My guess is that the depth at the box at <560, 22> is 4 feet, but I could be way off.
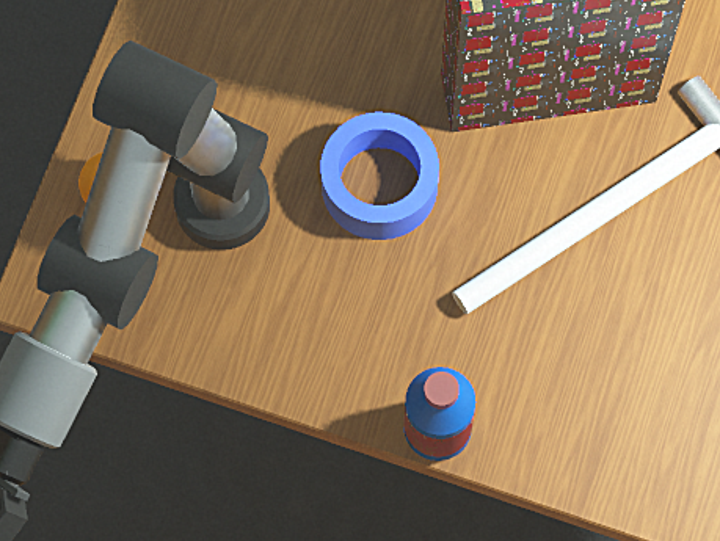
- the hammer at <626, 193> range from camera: 8 feet
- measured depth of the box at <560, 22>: 7 feet
